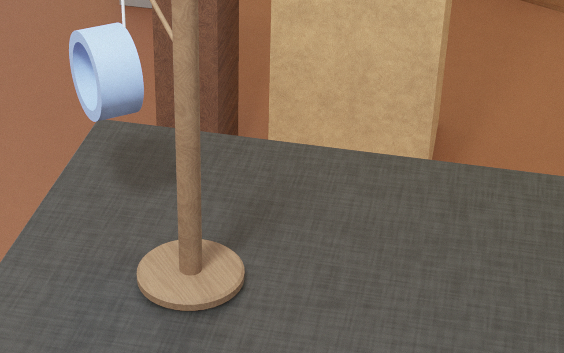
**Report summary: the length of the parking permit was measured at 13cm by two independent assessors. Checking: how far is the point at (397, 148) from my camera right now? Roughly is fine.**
241cm

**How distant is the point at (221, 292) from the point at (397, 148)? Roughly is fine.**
127cm

